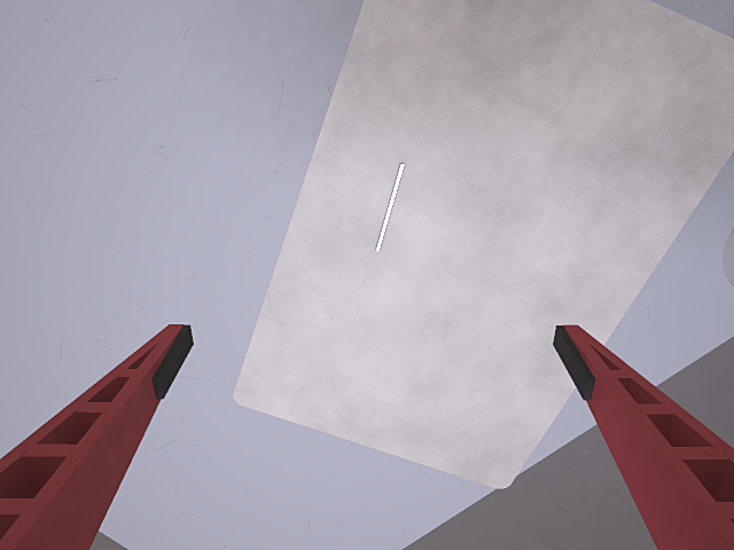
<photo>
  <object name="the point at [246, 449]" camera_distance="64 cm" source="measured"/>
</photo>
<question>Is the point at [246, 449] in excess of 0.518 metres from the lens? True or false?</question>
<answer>True.</answer>
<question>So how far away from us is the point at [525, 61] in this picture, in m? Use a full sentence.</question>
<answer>The camera is separated from the point at [525, 61] by 0.449 metres.</answer>
